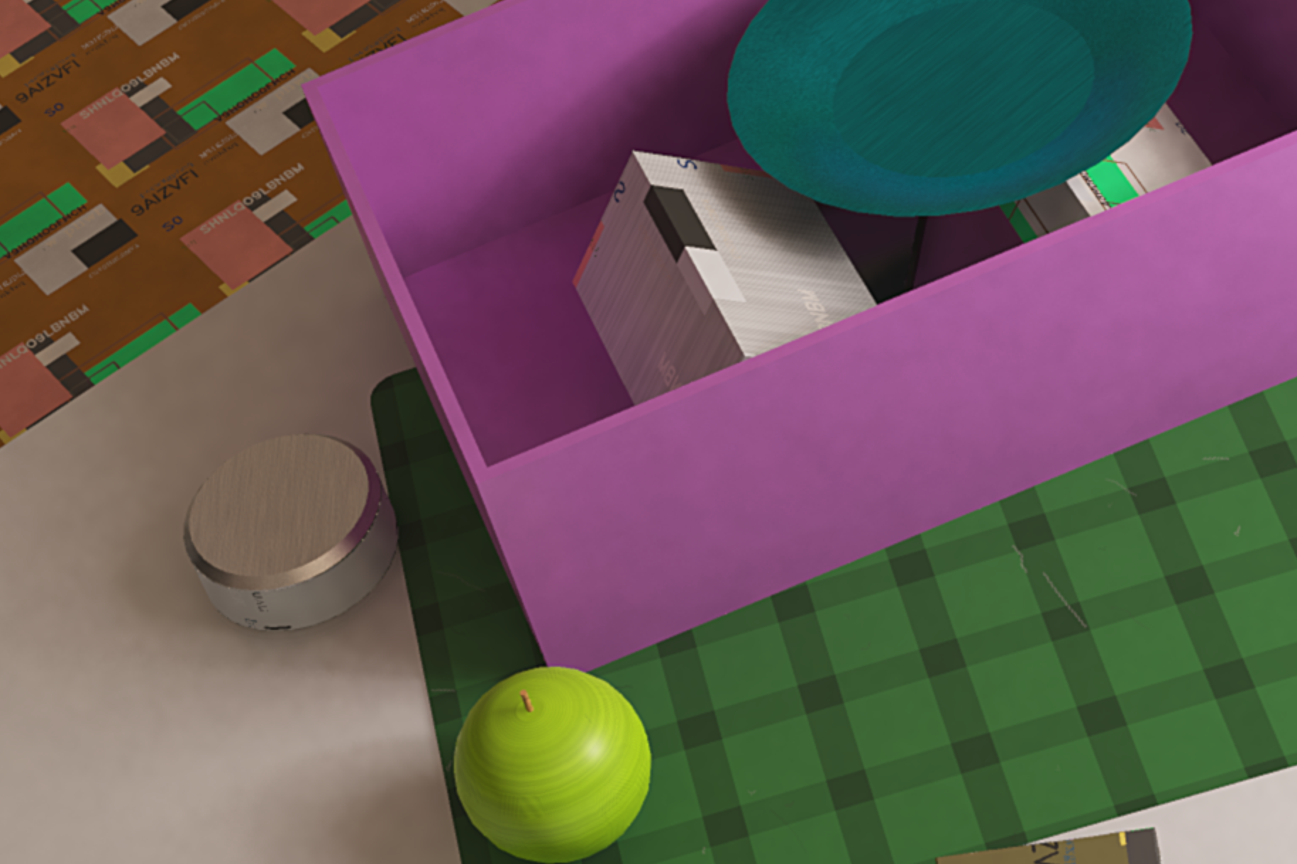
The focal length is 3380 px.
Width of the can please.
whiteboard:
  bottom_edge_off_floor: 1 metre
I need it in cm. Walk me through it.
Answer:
Distance: about 137.8 cm
Opposite edges: (199, 578), (383, 486)
Size in pixels = sqrt((383 - 199)^2 + (578 - 486)^2) = 206 px
Actual size = distance * size in pixels / focal length = 137.8 * 206 / 3380 = 8.4 cm
